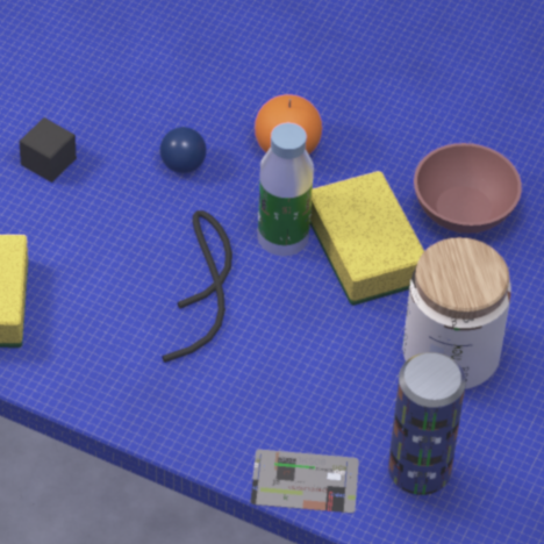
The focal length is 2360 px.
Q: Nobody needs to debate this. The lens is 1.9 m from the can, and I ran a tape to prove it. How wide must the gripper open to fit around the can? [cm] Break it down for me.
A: Distance from the camera ≈ 190.0 cm (your figure)
Endpoints: (394, 418), (458, 428)
Size in the image = √((458 - 394)² + (428 - 418)²) = 65 px
Physical size = distance from the camera × size in the image / focal length = 190.0 × 65 / 2360 = 5.2 cm
